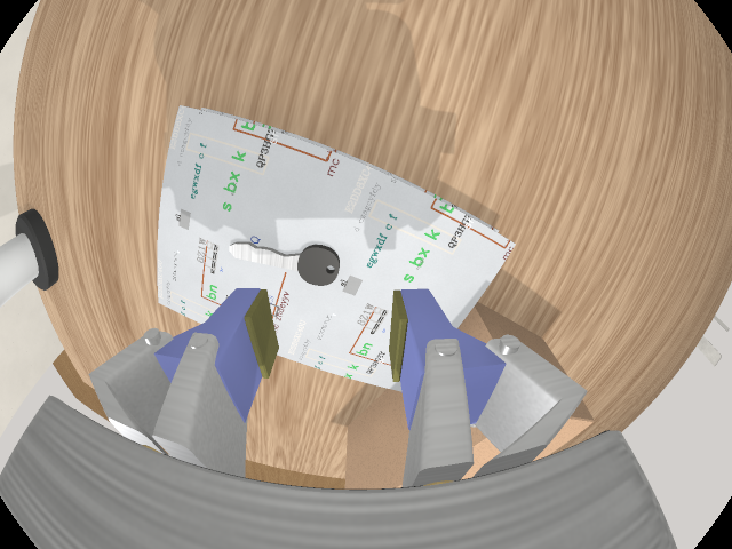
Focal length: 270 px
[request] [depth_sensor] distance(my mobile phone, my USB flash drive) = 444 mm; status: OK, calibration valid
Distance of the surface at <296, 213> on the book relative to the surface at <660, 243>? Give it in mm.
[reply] Looks like 295 mm.
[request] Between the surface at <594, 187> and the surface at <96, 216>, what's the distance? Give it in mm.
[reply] 343 mm
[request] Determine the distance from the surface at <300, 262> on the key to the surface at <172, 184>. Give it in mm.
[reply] The distance is about 76 mm.
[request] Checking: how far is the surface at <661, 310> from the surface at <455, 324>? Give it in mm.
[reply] Around 300 mm, point to point.
